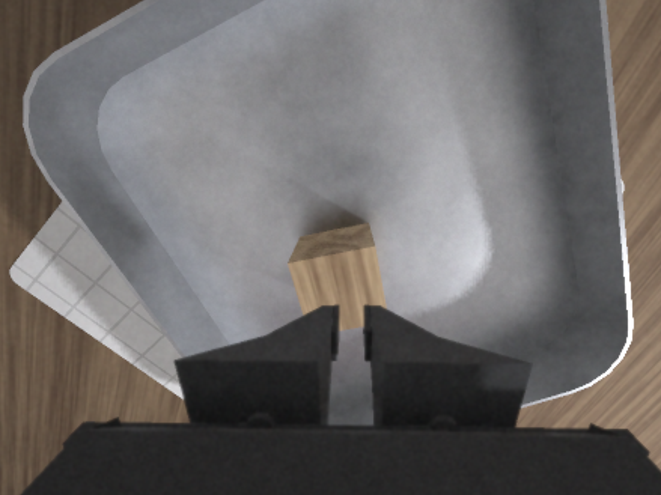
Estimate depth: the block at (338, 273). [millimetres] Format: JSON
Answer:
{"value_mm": 177}
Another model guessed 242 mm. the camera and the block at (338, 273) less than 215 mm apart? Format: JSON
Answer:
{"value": true}
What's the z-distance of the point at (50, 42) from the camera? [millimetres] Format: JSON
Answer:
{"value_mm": 197}
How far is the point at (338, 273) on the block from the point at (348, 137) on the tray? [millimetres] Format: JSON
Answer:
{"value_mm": 89}
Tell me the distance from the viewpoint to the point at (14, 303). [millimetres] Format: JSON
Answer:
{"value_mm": 260}
